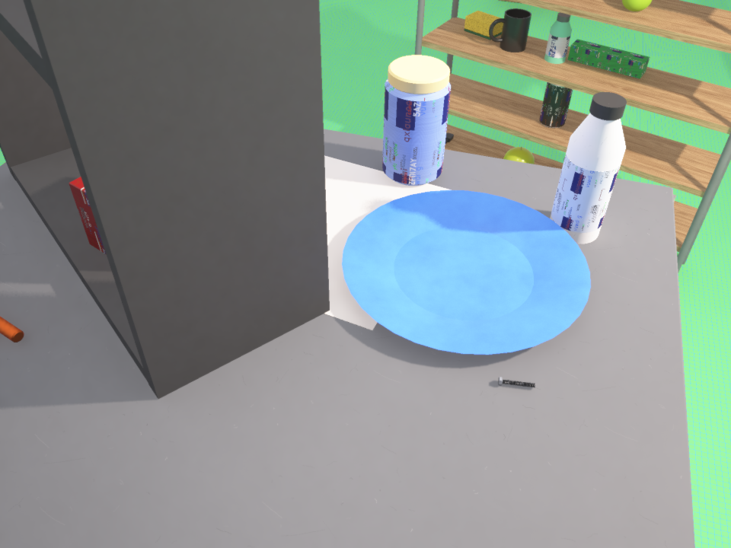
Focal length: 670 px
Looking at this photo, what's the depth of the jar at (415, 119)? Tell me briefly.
The jar at (415, 119) sits about 27.6 inches away.
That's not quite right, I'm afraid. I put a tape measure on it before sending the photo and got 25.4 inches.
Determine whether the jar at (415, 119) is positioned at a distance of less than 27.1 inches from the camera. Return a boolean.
true
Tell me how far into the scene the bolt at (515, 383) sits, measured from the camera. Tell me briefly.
That's 19.9 inches.
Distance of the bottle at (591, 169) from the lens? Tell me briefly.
22.9 inches.
